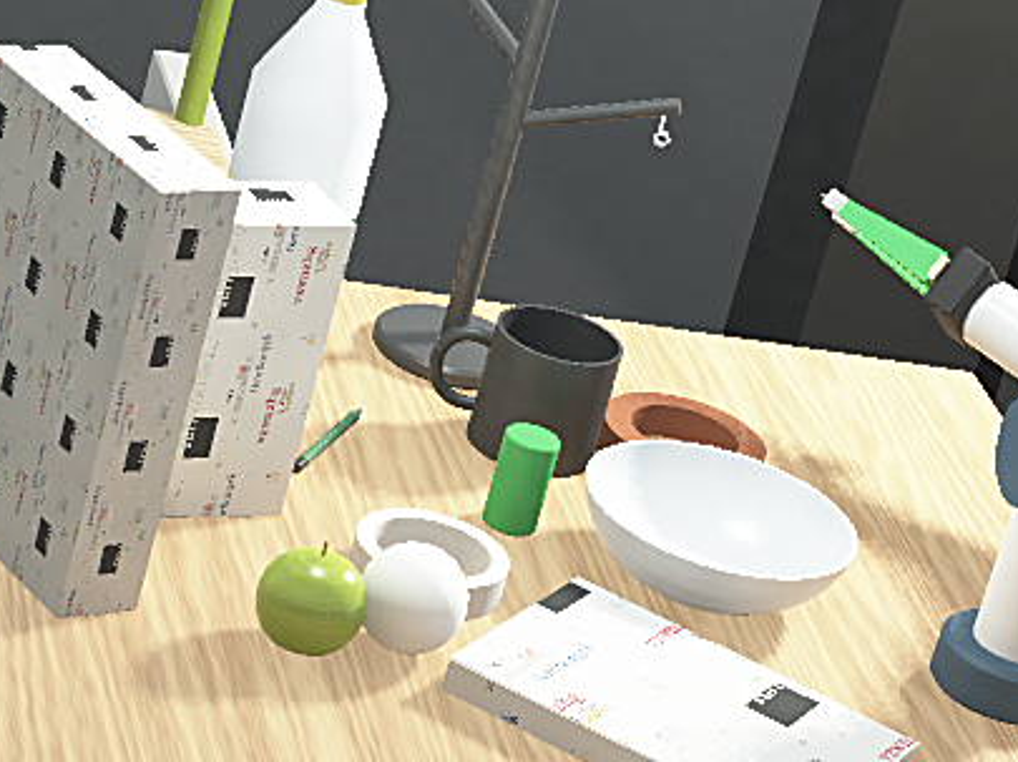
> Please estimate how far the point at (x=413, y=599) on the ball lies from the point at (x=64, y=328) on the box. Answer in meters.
0.26 metres
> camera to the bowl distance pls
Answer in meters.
2.85 metres
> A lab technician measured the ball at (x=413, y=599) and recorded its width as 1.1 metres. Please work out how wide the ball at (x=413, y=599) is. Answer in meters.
I think there's been a mix-up: it looks like 0.06 metres, not 1.1 metres.
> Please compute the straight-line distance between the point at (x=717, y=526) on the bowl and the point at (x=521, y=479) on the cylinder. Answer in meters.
0.15 metres
